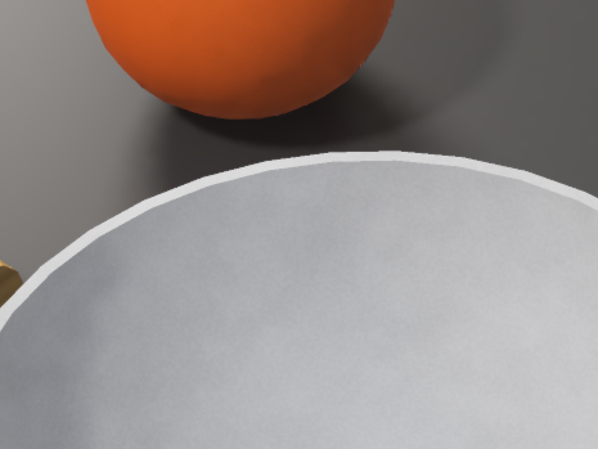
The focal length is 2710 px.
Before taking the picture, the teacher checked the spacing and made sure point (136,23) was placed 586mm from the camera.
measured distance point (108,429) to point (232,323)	34mm
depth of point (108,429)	526mm
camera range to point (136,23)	586mm
